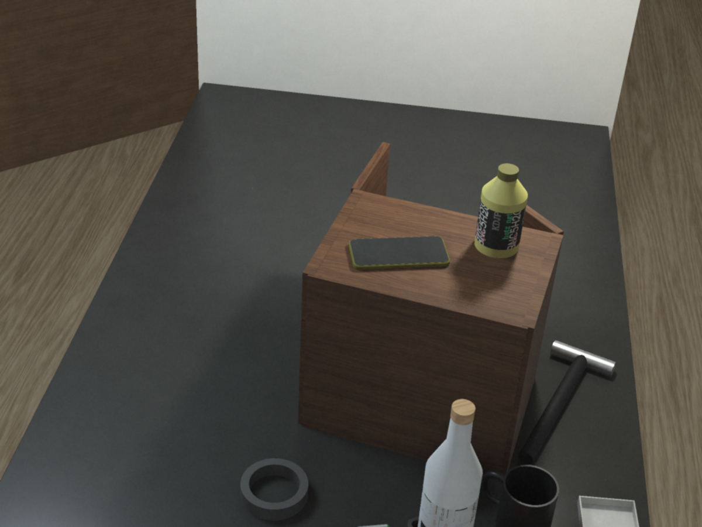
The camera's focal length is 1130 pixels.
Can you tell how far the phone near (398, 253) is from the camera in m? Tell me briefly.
Roughly 1.68 m from the viewpoint.
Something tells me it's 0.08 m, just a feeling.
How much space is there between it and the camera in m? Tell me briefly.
About 1.68 m.
